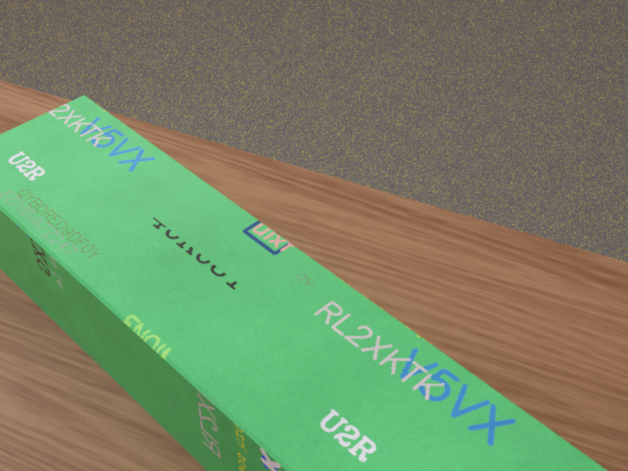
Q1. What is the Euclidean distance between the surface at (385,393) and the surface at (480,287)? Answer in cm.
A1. As the crow flies, the surface at (385,393) to the surface at (480,287) is 8.4 cm.

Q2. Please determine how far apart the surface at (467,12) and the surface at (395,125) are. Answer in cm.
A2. As the crow flies, the surface at (467,12) to the surface at (395,125) is 48.2 cm.

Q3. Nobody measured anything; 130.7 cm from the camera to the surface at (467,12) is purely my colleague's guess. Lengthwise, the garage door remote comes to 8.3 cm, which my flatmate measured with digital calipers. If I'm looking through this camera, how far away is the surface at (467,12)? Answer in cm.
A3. The depth of the surface at (467,12) is 202.7 cm.

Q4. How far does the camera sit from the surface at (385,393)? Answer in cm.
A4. The surface at (385,393) has a depth from the camera of 19.8 cm.

